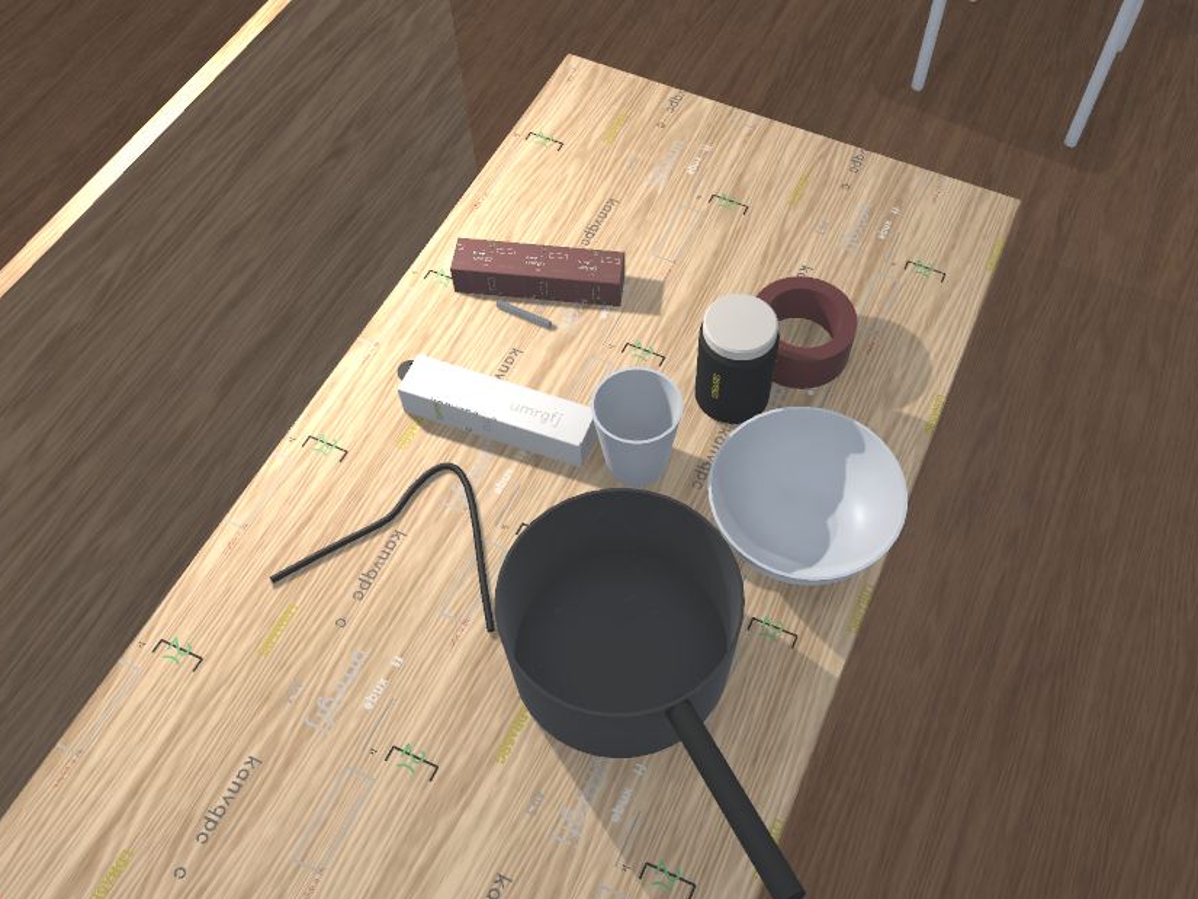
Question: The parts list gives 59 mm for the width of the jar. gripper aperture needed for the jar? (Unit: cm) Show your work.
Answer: Physical span ≈ 5.9 cm (given)
Answer: 5.9 cm
